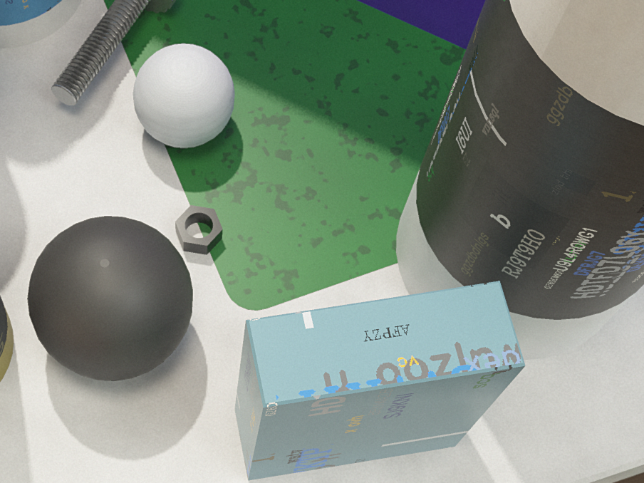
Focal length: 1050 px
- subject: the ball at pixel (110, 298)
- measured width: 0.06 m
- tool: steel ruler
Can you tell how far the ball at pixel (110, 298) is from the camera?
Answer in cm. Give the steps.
Real span = 6.0 cm (your figure)
Edges: (27, 298), (192, 298)
Span in pixels = 192 − 27 = 165 px
Distance from the camera = focal length × real span / span in pixels = 1050 × 6.0 / 165 = 38.2 cm
